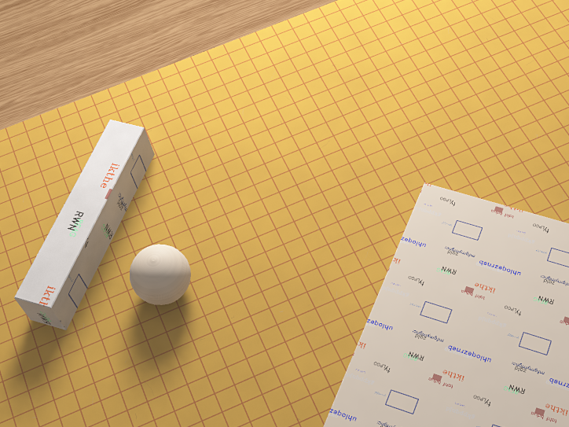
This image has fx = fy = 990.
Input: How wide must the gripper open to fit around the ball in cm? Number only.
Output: 5.2
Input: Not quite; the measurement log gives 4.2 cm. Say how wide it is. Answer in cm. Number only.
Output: 4.2
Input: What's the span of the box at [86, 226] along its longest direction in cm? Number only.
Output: 16.5
